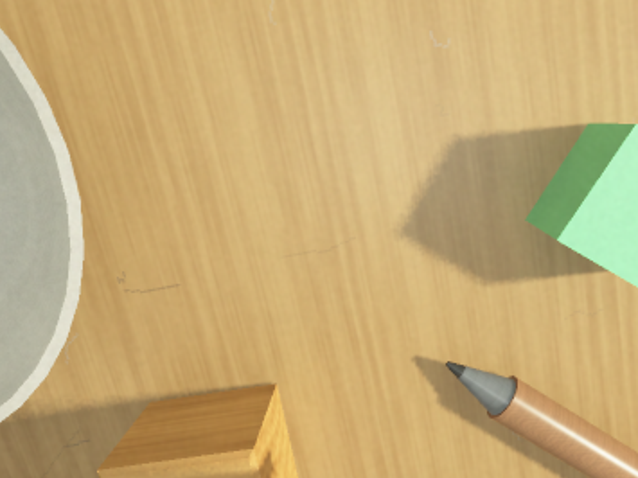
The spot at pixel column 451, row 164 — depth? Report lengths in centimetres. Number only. 15.8
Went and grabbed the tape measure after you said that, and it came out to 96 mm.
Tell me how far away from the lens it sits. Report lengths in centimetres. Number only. 9.6
